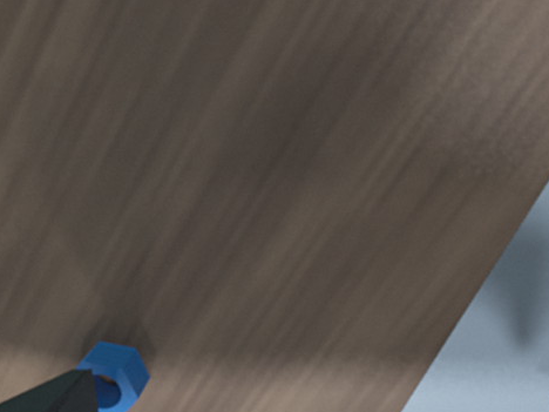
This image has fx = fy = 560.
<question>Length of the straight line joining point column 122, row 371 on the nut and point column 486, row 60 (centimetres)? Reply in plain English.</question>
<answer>approx 11 centimeters</answer>
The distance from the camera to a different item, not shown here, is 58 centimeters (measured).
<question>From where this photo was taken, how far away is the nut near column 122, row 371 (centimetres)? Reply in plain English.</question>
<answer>It's 14 centimeters away.</answer>
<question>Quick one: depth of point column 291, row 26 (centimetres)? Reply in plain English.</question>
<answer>Estimated at 12 centimeters.</answer>
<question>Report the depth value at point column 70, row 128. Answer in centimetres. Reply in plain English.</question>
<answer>Roughly 13 centimeters from the viewpoint.</answer>
